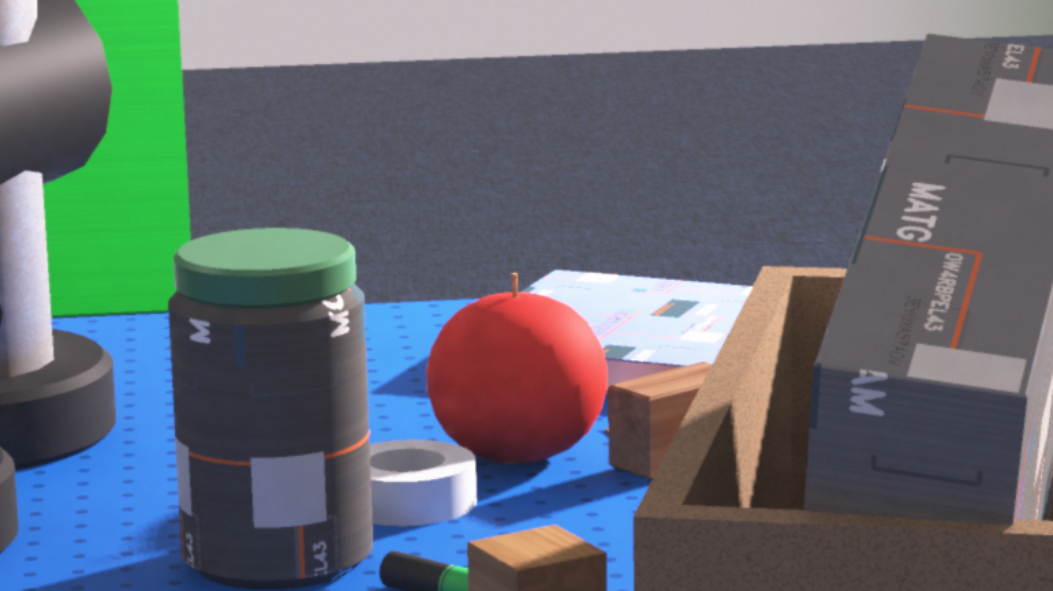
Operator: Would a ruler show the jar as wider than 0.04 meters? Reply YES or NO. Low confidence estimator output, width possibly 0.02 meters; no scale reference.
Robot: YES.
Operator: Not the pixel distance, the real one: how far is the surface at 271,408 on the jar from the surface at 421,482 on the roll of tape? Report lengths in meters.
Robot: Roughly 0.11 meters.
